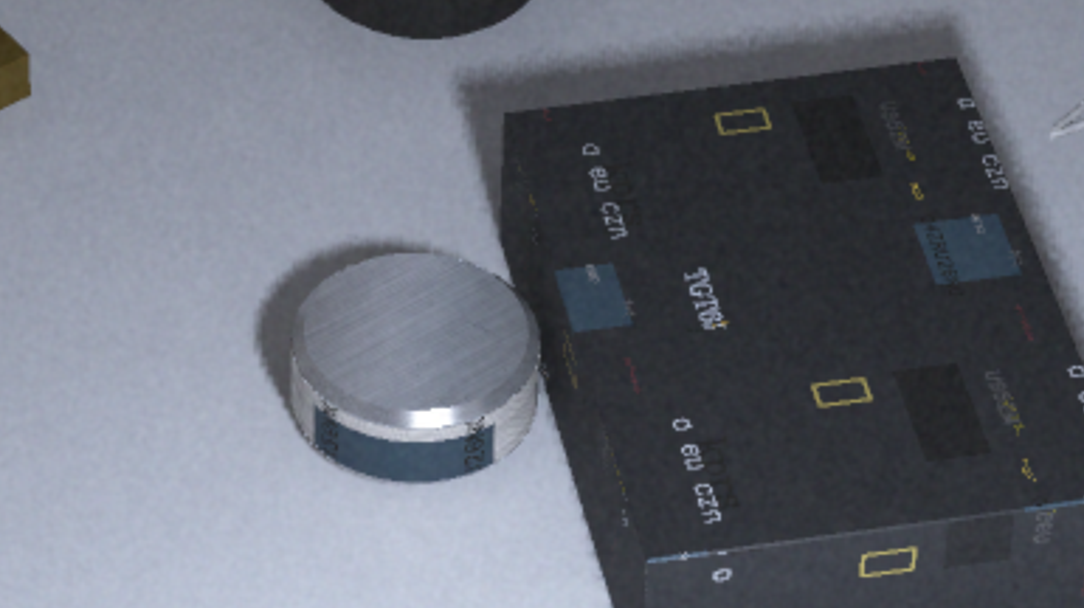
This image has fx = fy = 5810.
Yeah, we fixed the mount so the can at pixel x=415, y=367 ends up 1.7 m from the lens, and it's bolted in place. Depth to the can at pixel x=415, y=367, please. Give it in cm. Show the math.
Depth = 170.0 cm (as stated)
There's nothing to calculate: the depth is 170.0 cm.
